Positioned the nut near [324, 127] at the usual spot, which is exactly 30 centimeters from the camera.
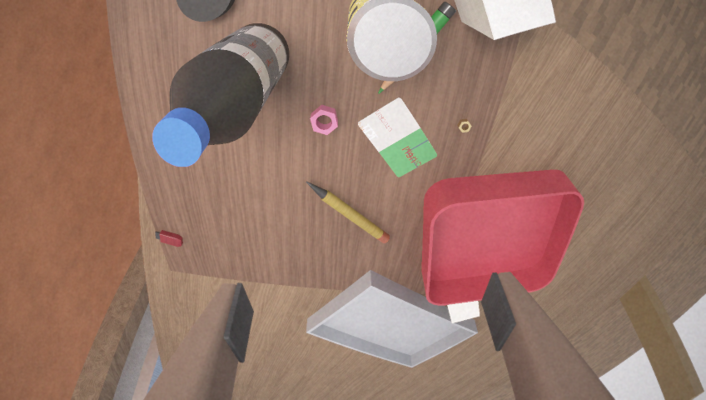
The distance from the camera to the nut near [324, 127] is 30 centimeters.
